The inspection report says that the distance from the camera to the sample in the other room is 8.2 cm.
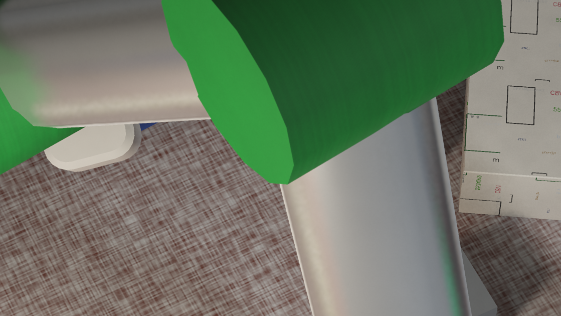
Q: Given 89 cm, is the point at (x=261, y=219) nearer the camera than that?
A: no
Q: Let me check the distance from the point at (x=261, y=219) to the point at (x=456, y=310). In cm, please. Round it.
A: 42
